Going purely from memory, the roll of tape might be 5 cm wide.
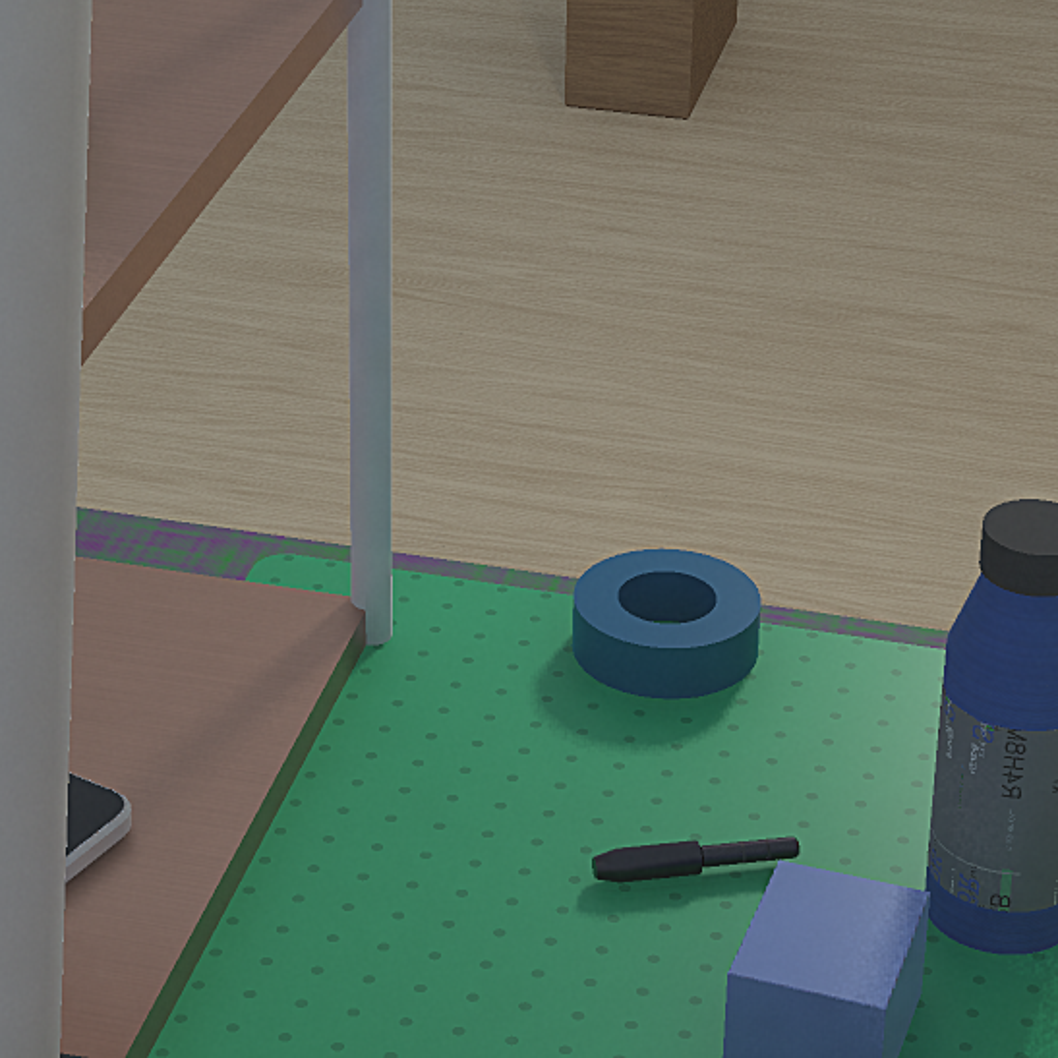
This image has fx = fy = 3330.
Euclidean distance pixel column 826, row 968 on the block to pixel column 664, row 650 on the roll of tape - 18 cm
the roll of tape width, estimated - 6 cm
